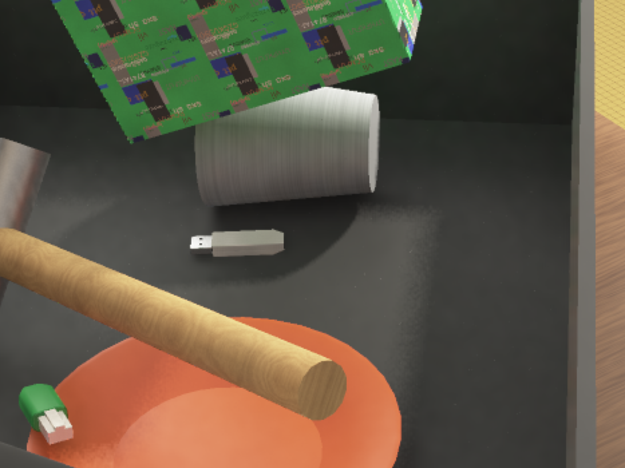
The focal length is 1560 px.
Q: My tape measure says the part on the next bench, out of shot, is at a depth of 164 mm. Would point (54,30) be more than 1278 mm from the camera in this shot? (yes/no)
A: no
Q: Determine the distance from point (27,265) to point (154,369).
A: 83 mm
